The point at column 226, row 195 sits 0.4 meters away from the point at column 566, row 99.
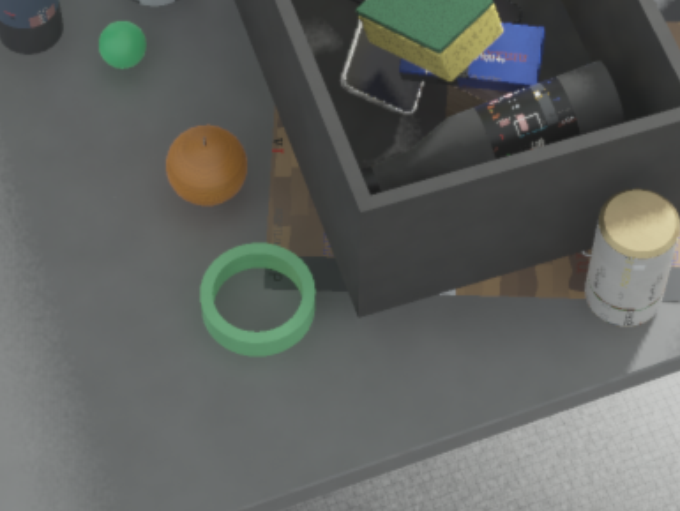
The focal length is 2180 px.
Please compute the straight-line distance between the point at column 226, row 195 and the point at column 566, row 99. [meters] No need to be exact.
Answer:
0.4
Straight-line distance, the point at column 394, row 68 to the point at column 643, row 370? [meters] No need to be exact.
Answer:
0.5
